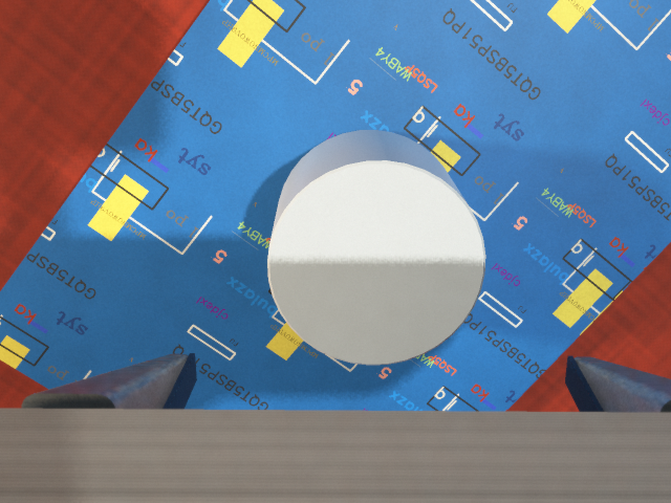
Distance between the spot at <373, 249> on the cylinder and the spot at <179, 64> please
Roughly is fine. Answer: 0.09 m.
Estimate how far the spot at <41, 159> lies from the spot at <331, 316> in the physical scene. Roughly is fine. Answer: 0.12 m.
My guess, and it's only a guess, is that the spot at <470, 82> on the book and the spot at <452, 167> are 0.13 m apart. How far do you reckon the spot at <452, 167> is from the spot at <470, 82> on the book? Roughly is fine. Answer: 0.03 m.
